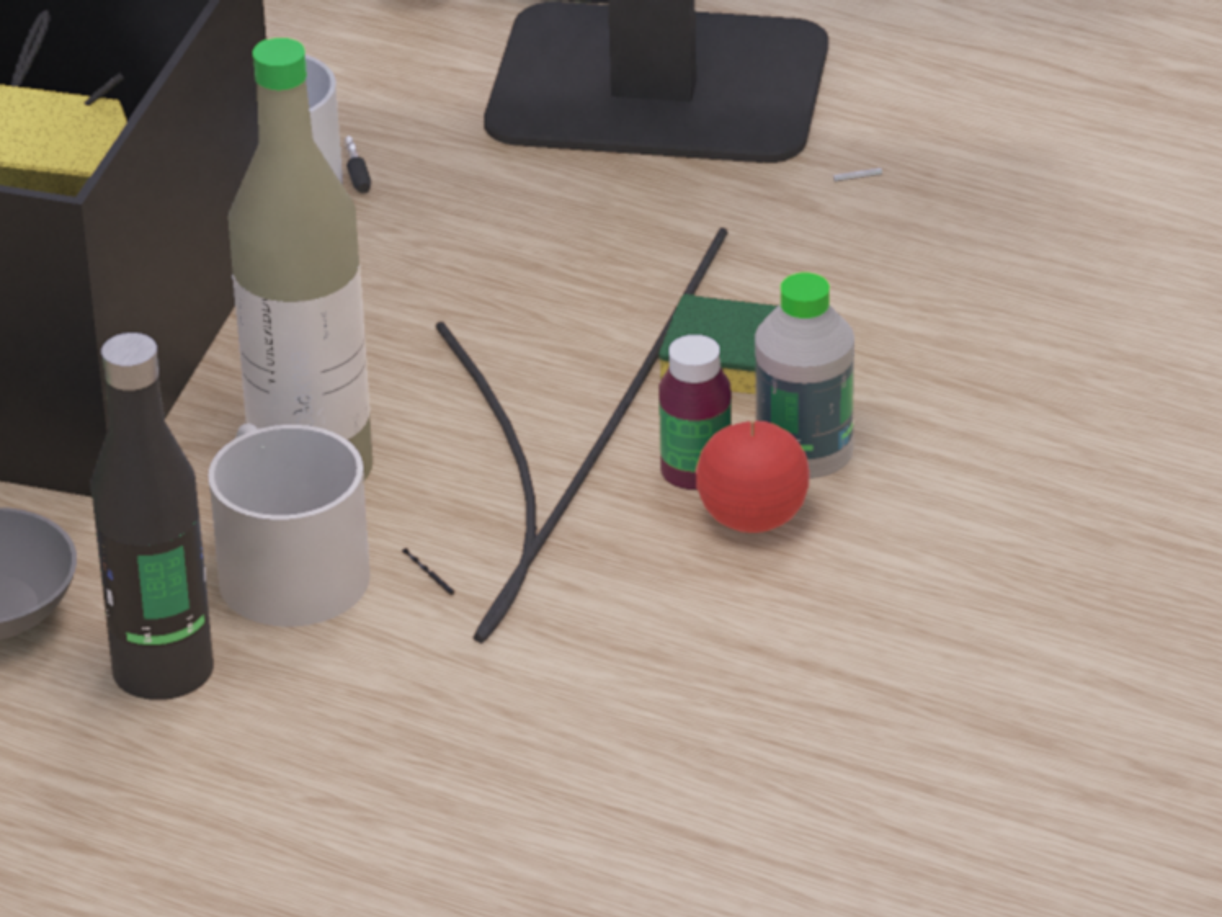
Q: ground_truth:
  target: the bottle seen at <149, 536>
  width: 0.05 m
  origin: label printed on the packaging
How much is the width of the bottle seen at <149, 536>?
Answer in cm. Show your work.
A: Real span: about 5.0 cm (as stated)
There's nothing to calculate: the width is 5.0 cm.
